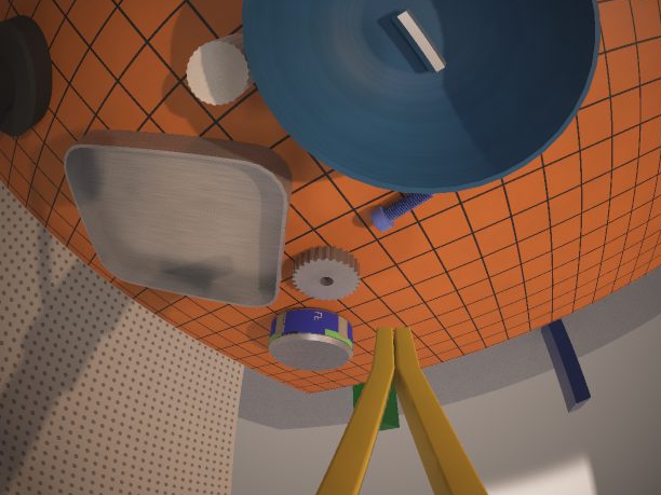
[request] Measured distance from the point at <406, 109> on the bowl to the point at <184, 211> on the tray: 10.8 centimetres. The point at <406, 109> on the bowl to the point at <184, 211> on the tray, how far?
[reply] 10.8 centimetres
